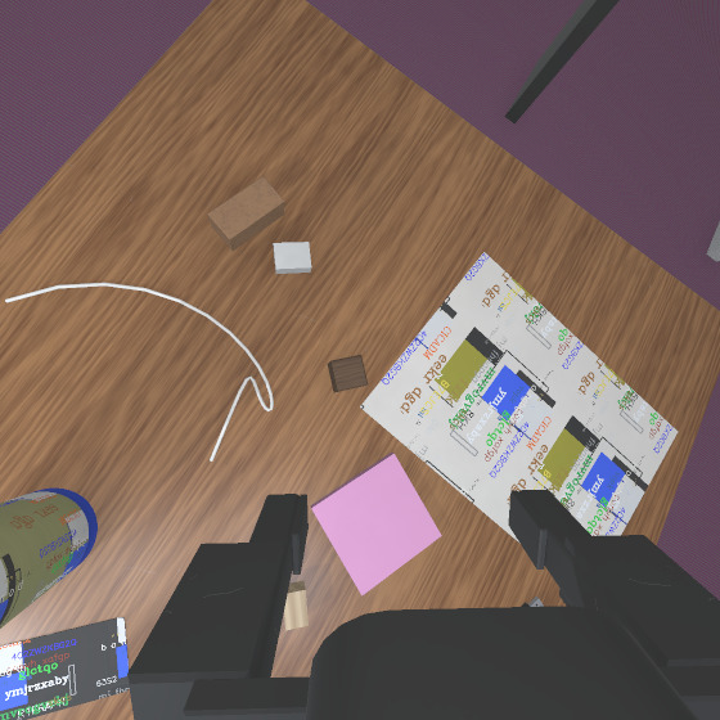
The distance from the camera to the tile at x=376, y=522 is 34.7 centimetres.
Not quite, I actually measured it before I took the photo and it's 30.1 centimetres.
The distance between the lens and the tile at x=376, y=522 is 30.1 centimetres.
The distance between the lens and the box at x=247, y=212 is 29.3 centimetres.
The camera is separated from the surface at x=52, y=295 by 27.9 centimetres.
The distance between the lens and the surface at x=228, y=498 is 28.8 centimetres.
